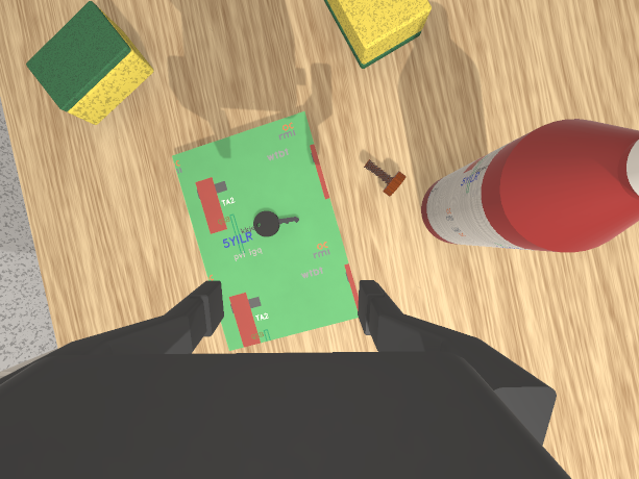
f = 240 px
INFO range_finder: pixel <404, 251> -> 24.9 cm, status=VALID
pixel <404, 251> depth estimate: 24.9 cm.
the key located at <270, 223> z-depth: 24 cm.
